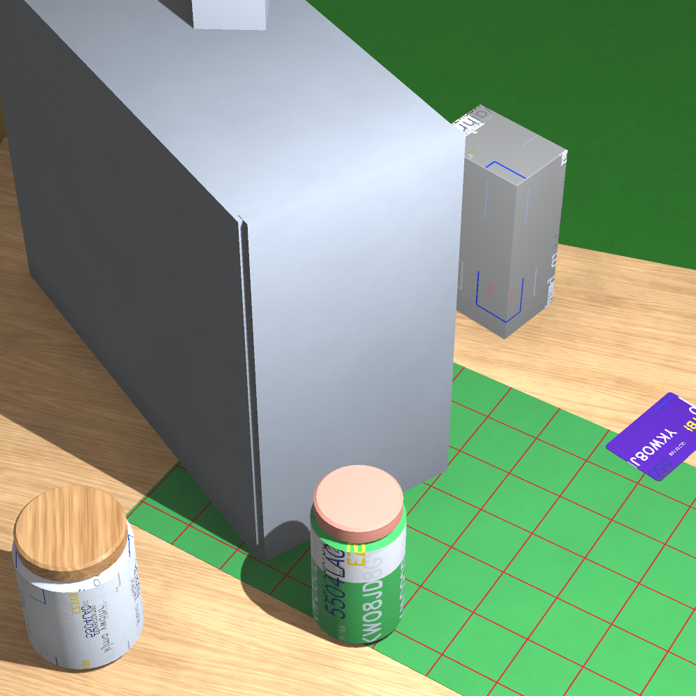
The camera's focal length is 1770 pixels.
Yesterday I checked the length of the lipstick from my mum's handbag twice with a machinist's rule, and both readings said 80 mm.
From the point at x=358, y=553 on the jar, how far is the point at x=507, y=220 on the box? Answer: Approximately 346 mm.
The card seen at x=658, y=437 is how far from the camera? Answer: Approximately 1399 mm.
